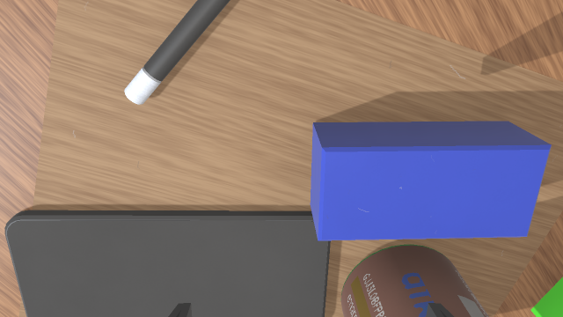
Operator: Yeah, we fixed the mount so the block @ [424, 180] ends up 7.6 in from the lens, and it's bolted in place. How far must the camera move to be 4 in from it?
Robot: 3.6 in
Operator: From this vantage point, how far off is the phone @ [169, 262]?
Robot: 9.5 in
